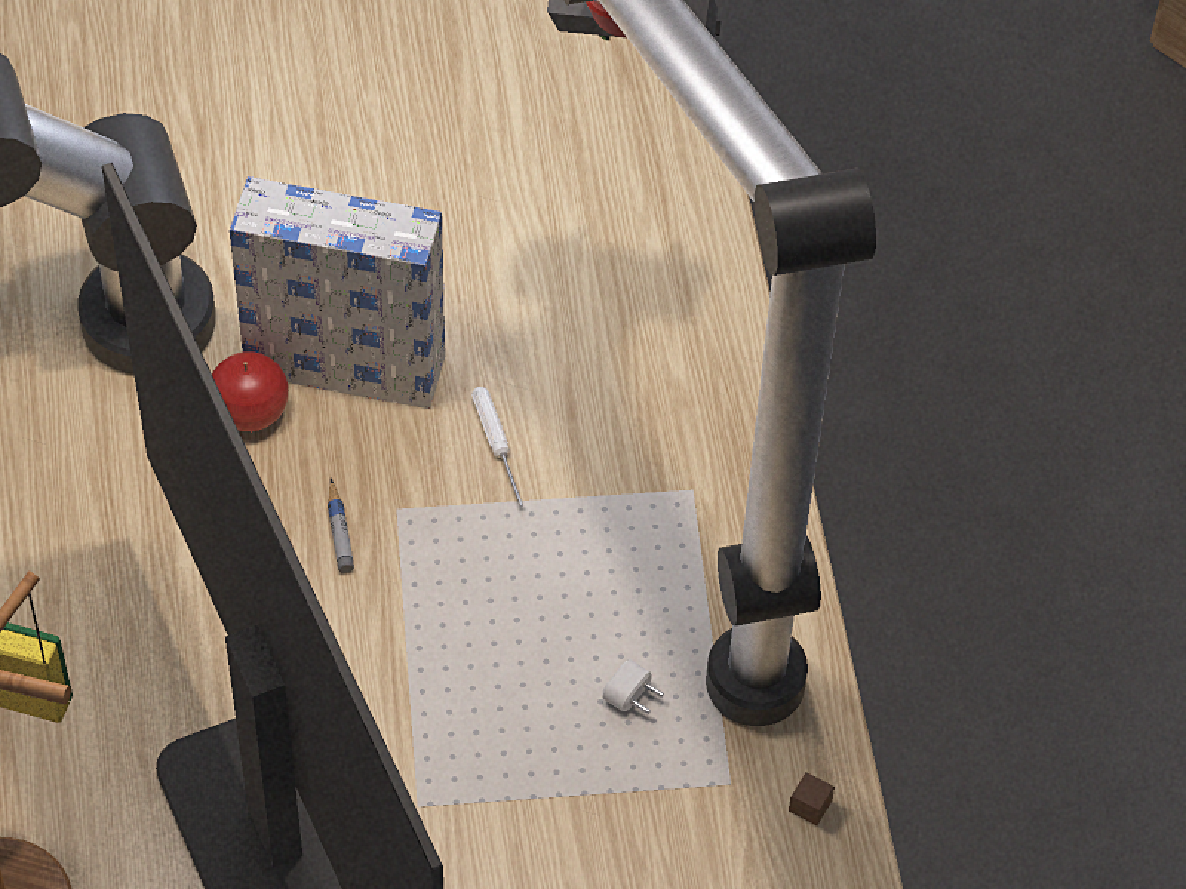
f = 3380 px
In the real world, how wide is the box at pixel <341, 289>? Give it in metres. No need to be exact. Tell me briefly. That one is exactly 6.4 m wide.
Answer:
About 0.2 m, going by the photo. Is 6.4 m a typo?
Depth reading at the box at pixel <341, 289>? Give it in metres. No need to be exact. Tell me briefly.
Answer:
Its depth is about 2.8 m.
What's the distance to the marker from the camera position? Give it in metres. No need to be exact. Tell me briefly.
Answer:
I'd estimate 2.8 m.
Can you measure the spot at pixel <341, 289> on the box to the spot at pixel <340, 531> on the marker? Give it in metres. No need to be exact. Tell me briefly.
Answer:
Approximately 0.2 m.
